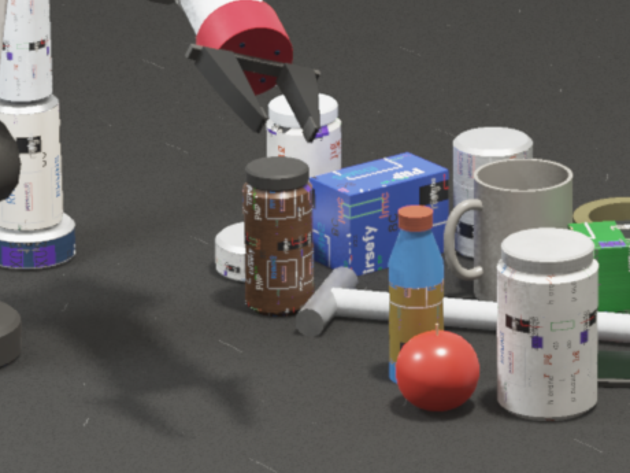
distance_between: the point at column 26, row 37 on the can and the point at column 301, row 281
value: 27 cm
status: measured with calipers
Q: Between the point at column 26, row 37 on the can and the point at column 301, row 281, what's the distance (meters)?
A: 0.27 m
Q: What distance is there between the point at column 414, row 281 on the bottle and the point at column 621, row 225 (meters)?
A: about 0.22 m
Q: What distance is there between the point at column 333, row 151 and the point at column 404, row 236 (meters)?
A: about 0.27 m
